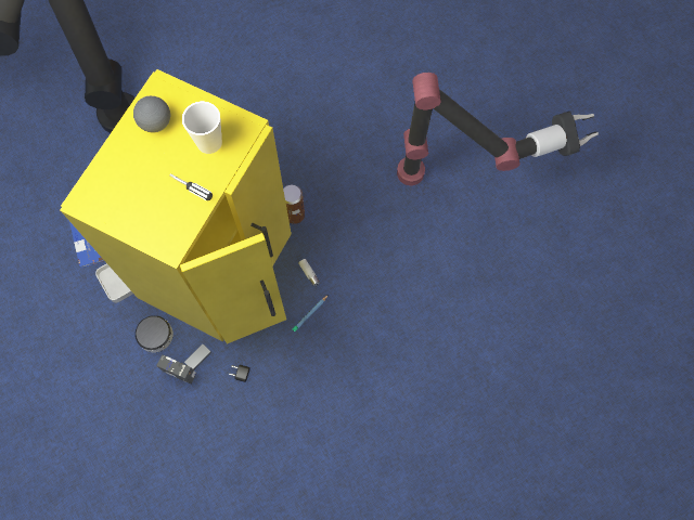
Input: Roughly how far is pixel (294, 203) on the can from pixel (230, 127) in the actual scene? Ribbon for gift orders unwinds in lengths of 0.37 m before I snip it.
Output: 0.43 m.
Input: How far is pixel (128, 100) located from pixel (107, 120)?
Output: 0.08 m.
